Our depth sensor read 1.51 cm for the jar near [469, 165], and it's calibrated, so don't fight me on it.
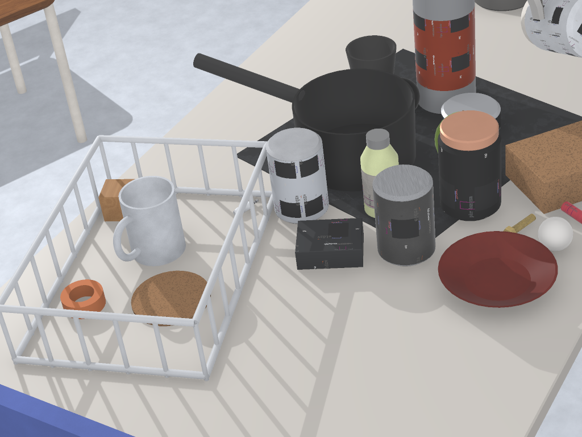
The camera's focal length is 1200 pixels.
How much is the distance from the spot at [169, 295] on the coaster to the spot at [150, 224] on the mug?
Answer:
0.09 metres
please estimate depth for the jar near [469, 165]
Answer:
I think there's been a mix-up: it looks like 1.51 metres, not 1.51 cm.
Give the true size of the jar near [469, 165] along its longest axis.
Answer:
0.14 metres
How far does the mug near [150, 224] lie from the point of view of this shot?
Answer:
1.52 metres
